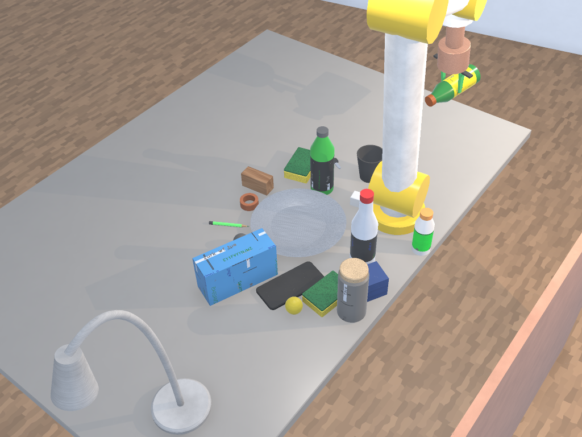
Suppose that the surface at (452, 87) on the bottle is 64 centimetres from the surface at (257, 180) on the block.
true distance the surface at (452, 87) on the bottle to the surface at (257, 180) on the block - 64 centimetres.
